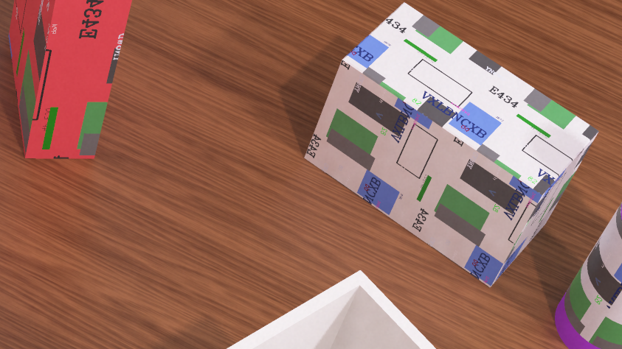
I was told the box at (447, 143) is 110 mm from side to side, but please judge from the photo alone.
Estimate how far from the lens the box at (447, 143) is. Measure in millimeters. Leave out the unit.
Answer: 970
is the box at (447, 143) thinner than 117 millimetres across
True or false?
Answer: False
